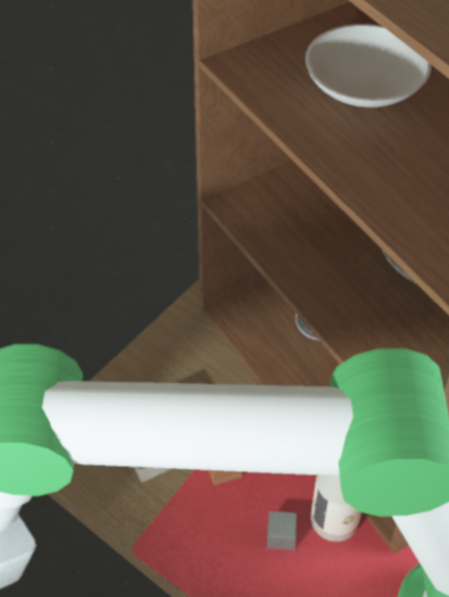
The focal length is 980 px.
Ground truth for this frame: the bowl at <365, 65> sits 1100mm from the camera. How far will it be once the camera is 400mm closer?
That comes to 700mm.
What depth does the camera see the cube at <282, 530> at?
That's 1224mm.
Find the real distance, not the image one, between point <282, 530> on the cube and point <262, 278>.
It comes to 425mm.
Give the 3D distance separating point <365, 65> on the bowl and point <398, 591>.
631mm
